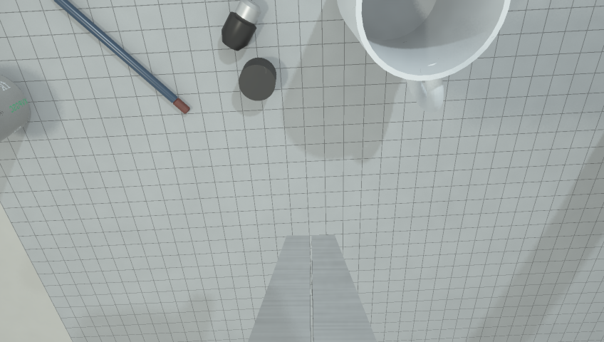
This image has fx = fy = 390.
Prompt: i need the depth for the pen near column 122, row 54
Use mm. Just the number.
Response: 299

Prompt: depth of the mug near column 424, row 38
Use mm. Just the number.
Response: 271

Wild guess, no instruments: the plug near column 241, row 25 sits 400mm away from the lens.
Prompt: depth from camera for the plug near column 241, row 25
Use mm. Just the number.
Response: 276

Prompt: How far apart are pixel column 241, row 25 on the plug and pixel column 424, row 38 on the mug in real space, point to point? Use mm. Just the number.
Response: 130

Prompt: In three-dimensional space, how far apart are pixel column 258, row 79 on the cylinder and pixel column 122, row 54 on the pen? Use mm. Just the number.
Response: 108

